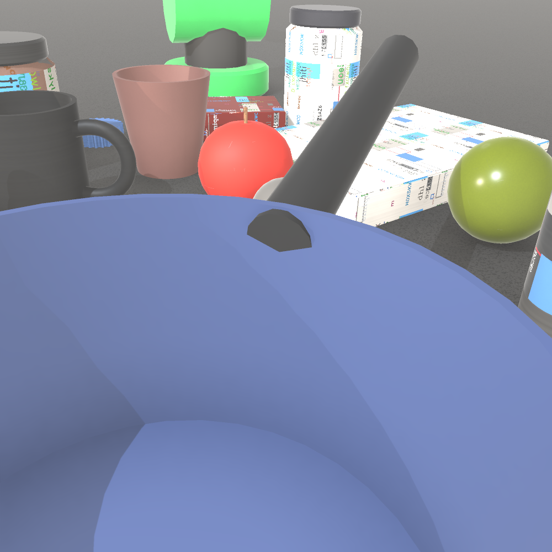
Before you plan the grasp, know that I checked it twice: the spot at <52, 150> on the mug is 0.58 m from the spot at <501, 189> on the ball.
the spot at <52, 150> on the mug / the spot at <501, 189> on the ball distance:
0.58 m.
